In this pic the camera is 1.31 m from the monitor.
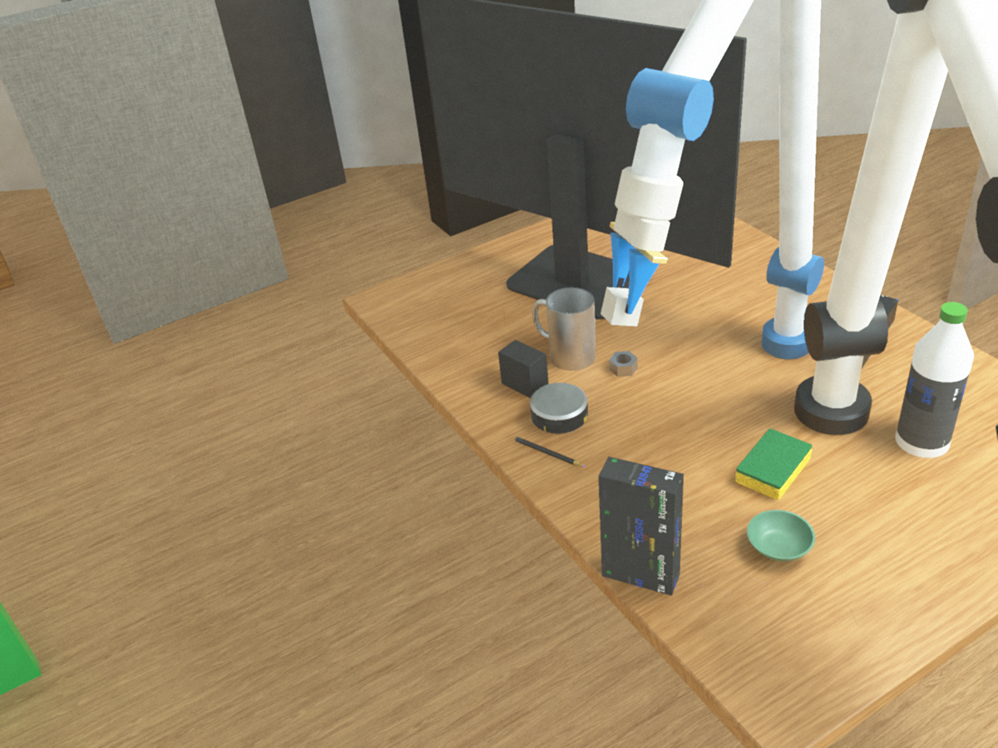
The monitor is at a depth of 1.31 m.
